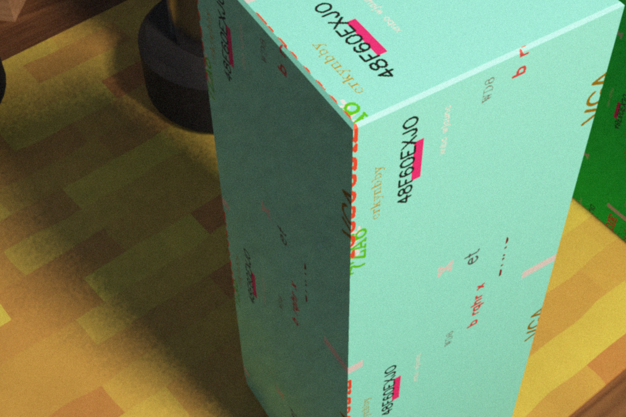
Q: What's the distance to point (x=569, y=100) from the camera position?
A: 9.6 inches.
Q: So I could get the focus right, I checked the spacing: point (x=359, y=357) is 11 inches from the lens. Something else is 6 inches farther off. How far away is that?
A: 17 inches.
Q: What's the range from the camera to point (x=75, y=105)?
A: 19.8 inches.
